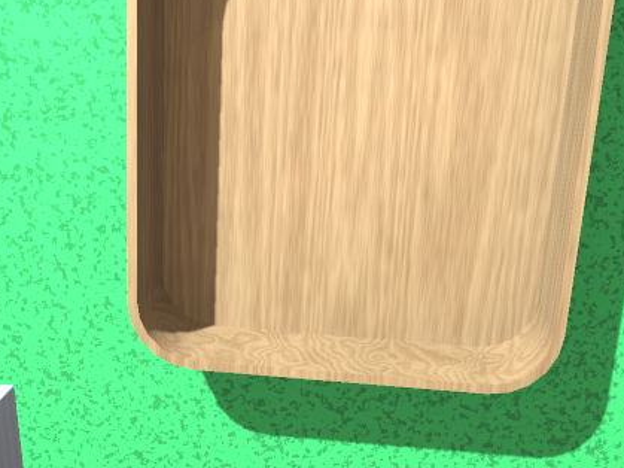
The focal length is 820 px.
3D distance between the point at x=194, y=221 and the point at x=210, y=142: 4 centimetres
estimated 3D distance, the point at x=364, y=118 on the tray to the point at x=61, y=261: 16.8 centimetres
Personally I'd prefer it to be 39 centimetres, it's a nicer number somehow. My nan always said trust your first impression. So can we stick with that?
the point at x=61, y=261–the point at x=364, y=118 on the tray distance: 16.8 centimetres
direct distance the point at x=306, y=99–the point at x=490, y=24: 9 centimetres
